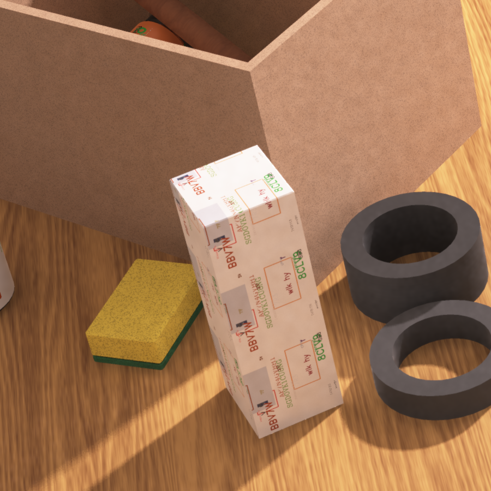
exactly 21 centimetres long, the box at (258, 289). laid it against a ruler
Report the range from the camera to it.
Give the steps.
Physical span = 21.0 cm (your figure)
Endpoints: (224, 158), (296, 423)
Span in the image = √((296 − 224)² + (423 − 158)²) = 275 px
Focal length ≈ 2210 px
Depth = focal length × physical span / span in the image = 2210 × 21.0 / 275 = 168.8 cm
